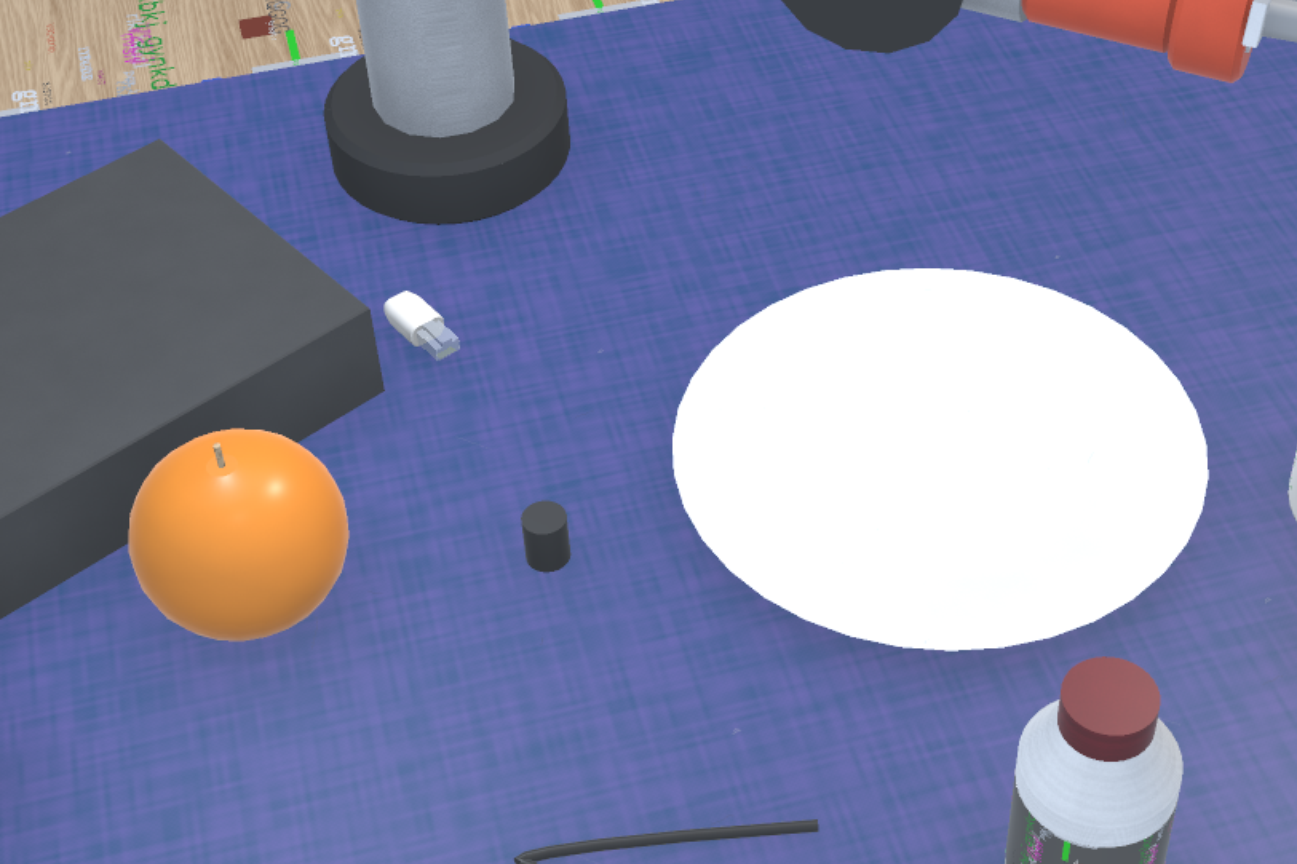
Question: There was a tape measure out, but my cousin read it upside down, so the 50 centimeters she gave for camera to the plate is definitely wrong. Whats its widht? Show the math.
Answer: Depth ≈ 84.9 cm
Edges: (672, 439), (1206, 478)
Size in pixels = √((1206 - 672)² + (478 - 439)²) = 535 px
Focal length ≈ 2160 px
Physical size = depth · size in pixels / focal length = 84.9 · 535 / 2160 = 21.0 cm
